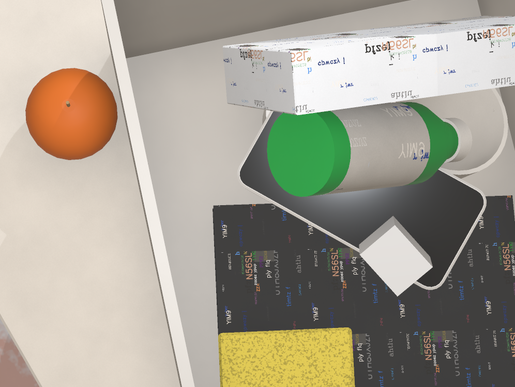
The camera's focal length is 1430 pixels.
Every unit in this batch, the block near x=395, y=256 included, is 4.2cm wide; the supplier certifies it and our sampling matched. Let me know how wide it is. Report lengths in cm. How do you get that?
Physical span = 4.2 cm (as stated)
There's nothing to calculate: the width is 4.2 cm.
